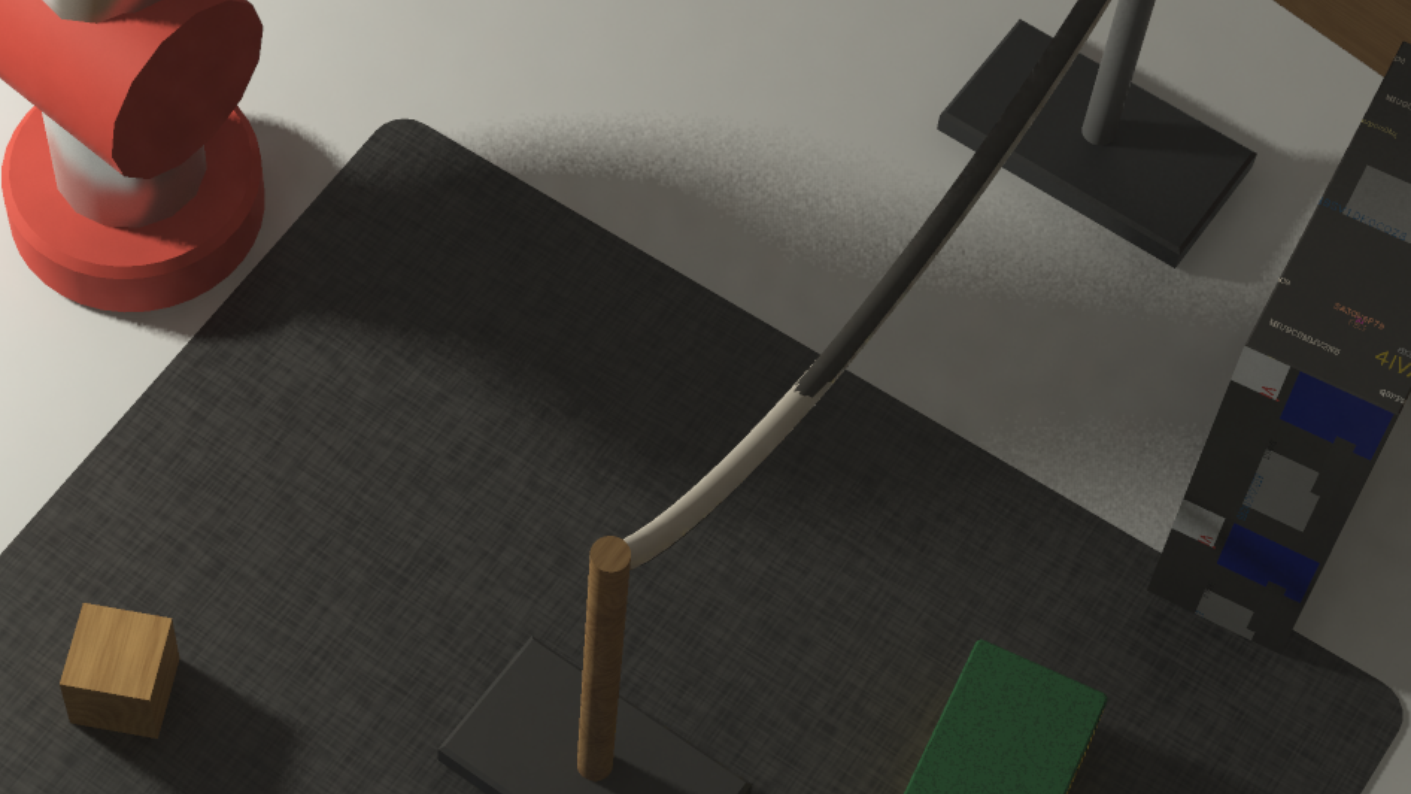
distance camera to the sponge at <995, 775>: 1240 mm
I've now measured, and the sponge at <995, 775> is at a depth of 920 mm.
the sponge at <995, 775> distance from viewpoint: 920 mm
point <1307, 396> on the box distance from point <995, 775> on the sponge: 148 mm
